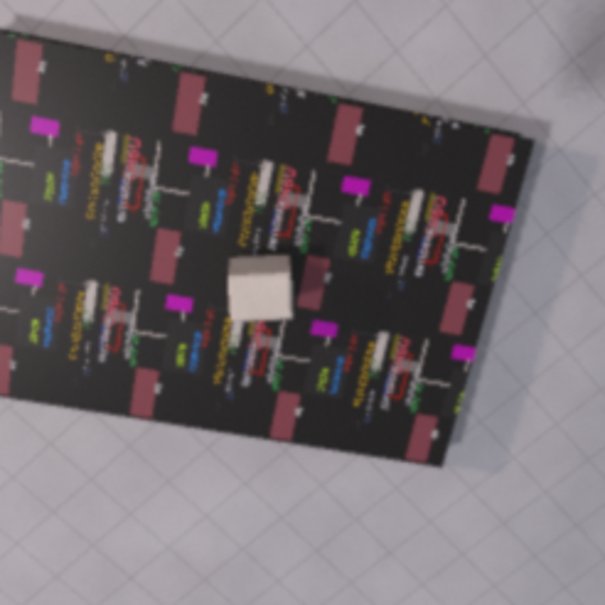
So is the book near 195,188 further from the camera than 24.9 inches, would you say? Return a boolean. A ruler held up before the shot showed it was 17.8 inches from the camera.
False
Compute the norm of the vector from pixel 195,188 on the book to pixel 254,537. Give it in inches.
Taking depth into account, pixel 195,188 on the book and pixel 254,537 are 9.2 inches apart.
